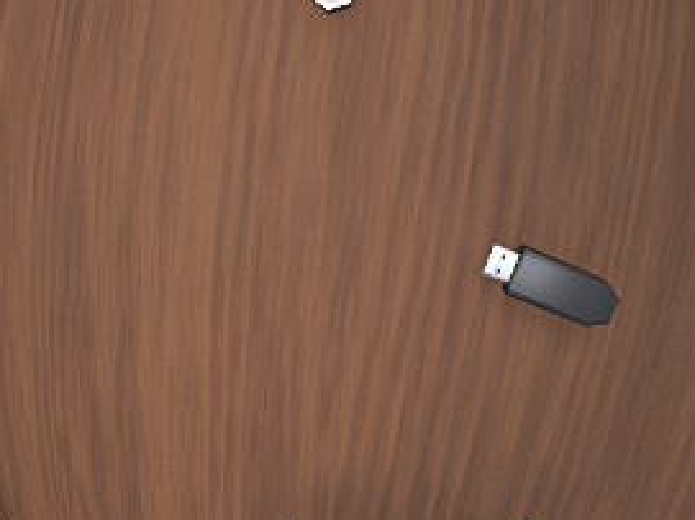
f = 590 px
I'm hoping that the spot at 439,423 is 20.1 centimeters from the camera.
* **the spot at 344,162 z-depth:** 14 centimeters
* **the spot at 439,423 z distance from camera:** 15.2 centimeters
